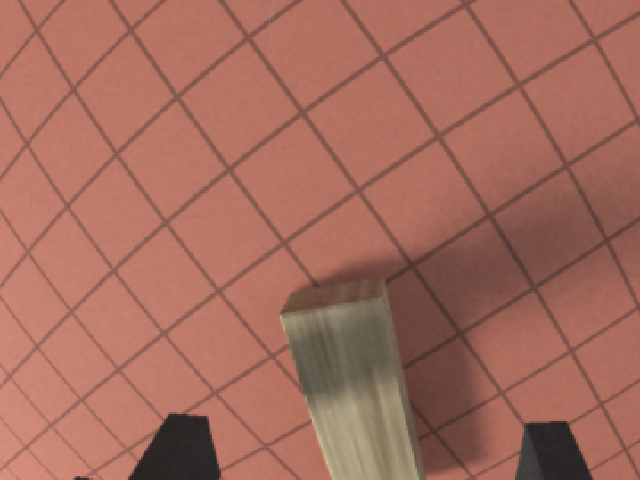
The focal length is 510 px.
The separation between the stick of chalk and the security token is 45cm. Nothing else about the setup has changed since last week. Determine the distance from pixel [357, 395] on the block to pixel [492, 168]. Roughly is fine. about 9cm
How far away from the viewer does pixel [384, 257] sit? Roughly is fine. about 17cm
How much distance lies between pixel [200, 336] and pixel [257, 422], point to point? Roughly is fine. about 4cm
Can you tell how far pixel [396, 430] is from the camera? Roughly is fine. about 17cm
